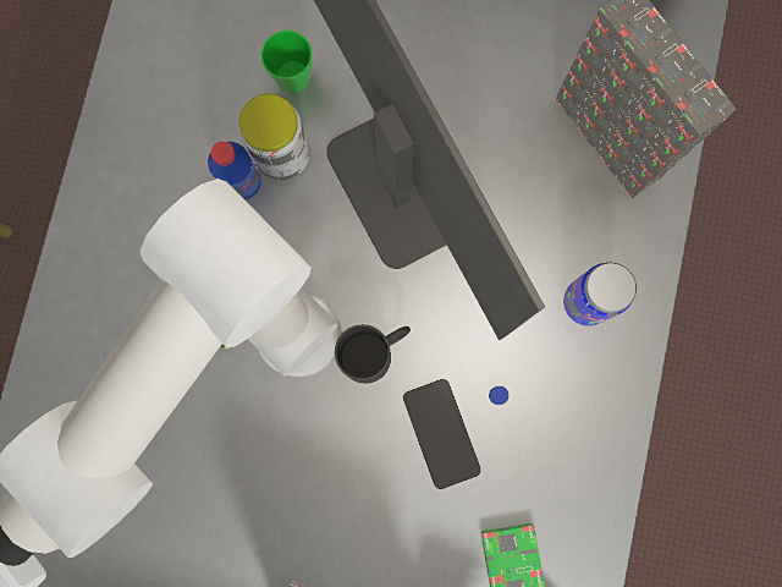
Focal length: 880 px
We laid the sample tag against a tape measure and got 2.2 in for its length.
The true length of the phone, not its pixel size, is 6 in.
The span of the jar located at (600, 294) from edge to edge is 3 in.
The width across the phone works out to 3 in.
